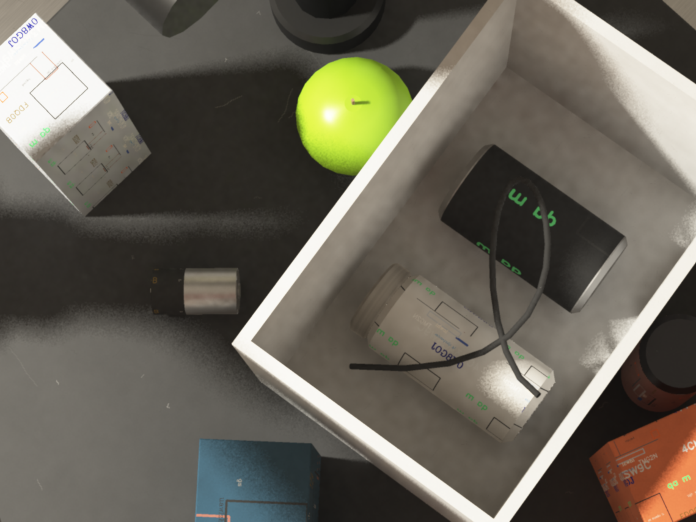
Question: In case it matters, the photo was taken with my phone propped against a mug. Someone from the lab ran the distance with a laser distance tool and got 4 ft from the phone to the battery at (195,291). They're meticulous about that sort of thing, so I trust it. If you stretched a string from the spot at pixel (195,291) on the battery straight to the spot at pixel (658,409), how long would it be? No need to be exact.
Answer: 1 ft.

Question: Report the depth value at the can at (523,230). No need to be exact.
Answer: 4 ft.

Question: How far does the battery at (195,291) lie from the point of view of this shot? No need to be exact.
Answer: 4 ft.

